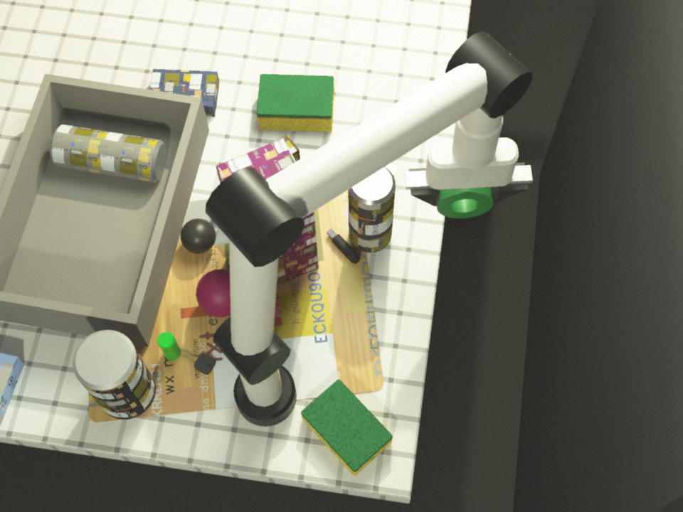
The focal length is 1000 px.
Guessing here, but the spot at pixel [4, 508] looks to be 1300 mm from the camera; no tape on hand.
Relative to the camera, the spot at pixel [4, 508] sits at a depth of 1958 mm.
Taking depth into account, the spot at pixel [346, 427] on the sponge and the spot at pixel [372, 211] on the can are 240 mm apart.
